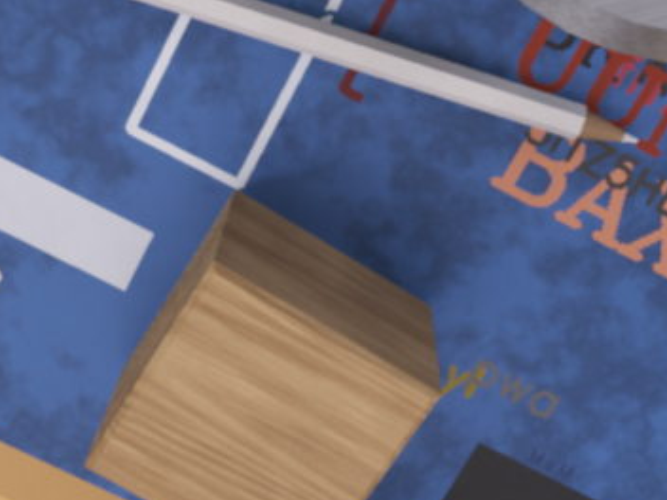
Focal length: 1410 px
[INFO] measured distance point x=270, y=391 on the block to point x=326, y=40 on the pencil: 6.9 cm
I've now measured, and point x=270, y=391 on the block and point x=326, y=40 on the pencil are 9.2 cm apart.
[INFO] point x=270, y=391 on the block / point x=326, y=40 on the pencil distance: 9.2 cm
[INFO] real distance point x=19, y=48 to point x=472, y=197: 12.6 cm
